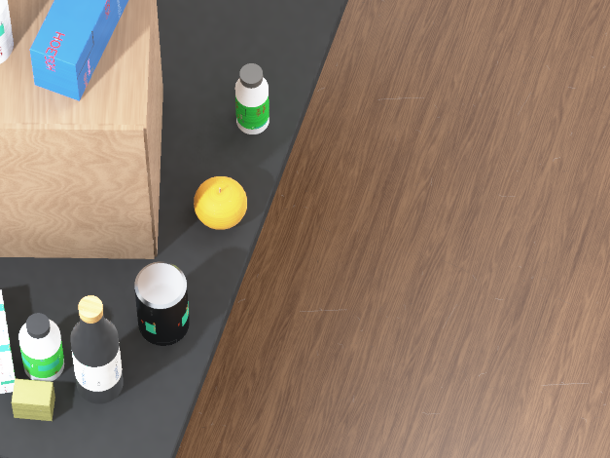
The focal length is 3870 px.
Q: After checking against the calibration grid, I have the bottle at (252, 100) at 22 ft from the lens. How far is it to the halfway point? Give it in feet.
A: 11 ft
